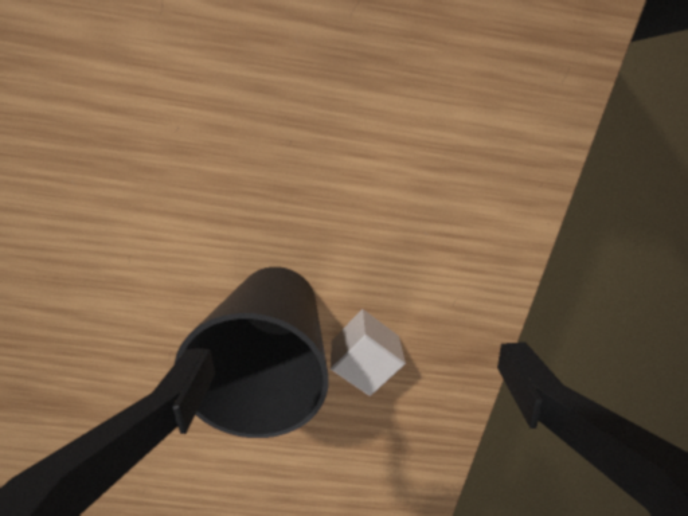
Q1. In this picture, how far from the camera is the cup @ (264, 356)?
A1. Roughly 0.266 metres from the viewpoint.

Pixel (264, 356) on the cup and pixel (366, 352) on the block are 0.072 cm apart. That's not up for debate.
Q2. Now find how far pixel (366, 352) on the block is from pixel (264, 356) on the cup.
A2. Roughly 0.072 metres. The 0.072 cm figure must have the wrong number or unit.

